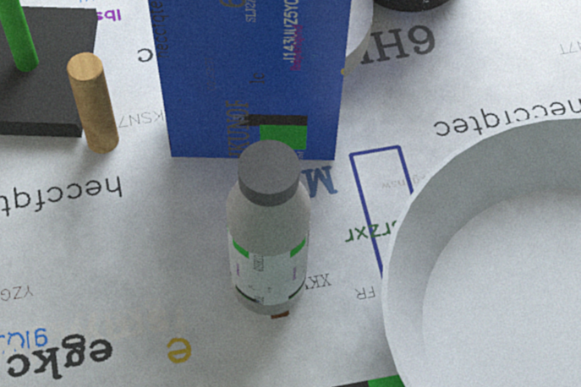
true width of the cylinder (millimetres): 20
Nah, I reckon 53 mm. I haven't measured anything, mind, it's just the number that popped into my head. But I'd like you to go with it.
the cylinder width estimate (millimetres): 20
